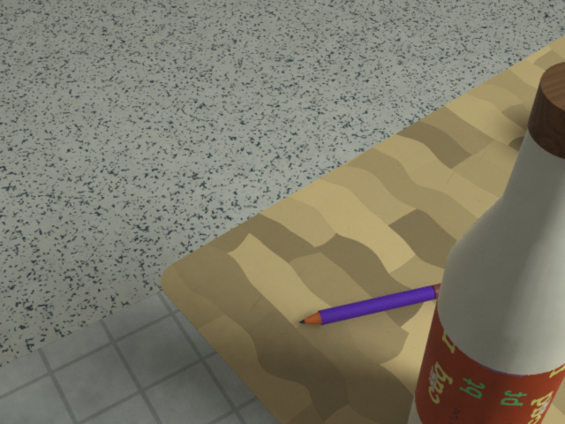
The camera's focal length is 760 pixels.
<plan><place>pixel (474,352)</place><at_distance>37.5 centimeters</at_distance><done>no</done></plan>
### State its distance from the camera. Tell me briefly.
The depth of pixel (474,352) is 29.9 centimeters.

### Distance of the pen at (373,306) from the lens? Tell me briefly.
The distance from the camera to the pen at (373,306) is 45.3 centimeters.

